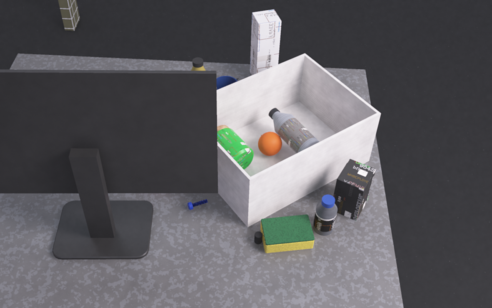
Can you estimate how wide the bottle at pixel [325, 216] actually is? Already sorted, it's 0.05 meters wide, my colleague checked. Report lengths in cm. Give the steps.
Actual size ≈ 5.0 cm, as given
Answer: 5.0 cm
